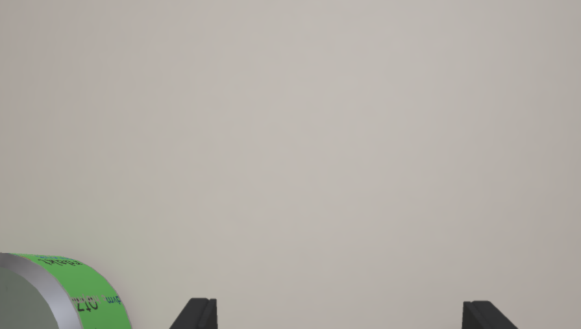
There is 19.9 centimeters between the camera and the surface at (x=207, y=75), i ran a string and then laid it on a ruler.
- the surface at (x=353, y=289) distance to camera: 16.1 centimeters
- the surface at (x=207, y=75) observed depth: 19.9 centimeters
